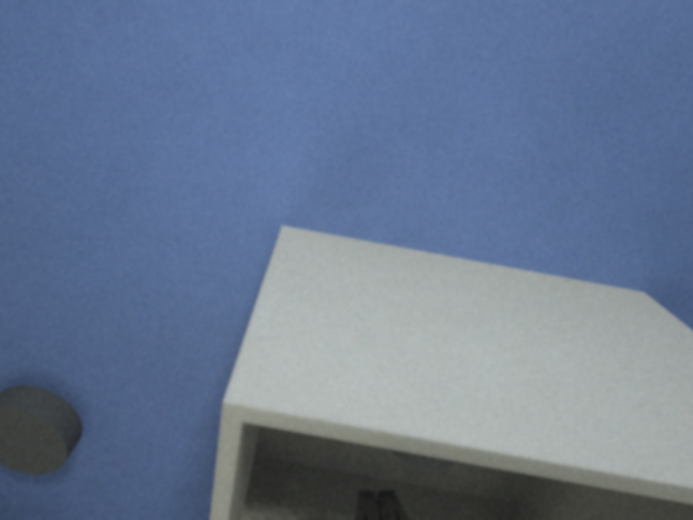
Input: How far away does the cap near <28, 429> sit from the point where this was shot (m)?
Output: 0.183
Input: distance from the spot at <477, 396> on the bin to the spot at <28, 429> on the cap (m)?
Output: 0.2
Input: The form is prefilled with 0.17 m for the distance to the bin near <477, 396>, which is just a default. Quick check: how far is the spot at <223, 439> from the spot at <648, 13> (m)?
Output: 0.159
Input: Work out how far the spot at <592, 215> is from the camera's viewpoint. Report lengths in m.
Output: 0.158
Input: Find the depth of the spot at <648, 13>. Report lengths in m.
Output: 0.131
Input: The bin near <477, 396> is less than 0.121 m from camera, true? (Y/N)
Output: Y
